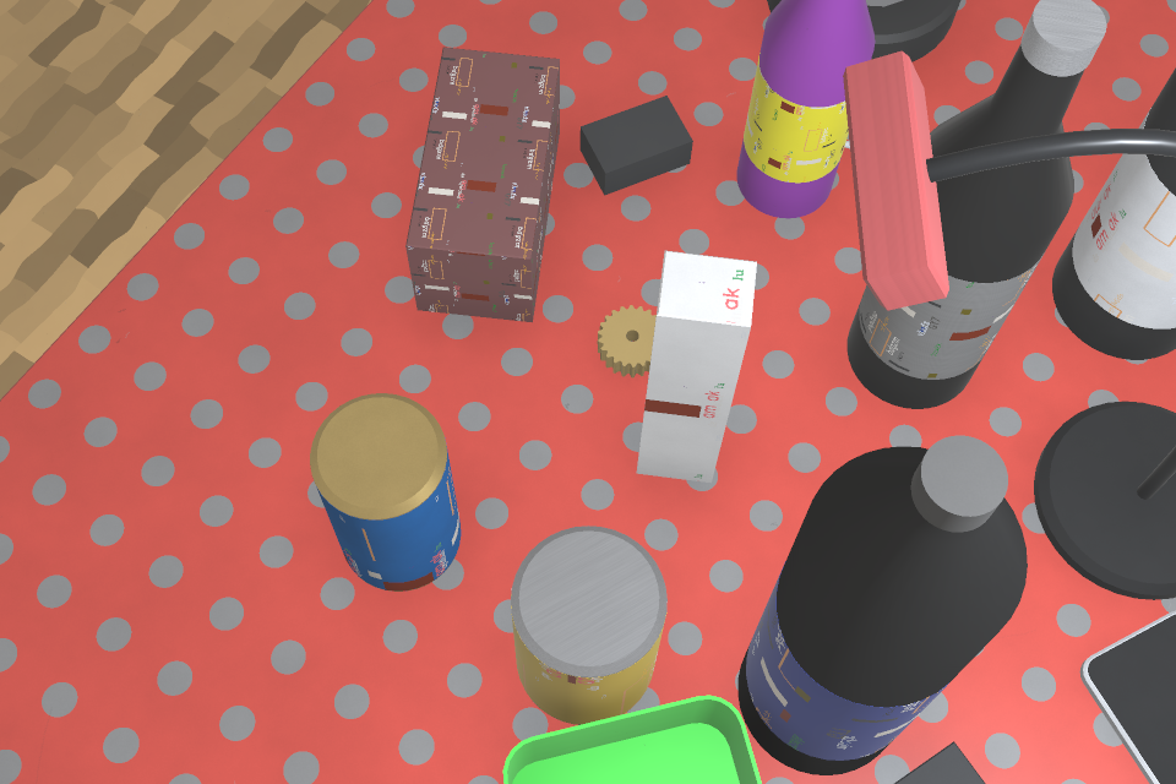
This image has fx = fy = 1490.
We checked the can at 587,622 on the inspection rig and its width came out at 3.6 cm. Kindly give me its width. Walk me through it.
Physical size ≈ 3.6 cm (as stated)
So the width is 3.6 cm.
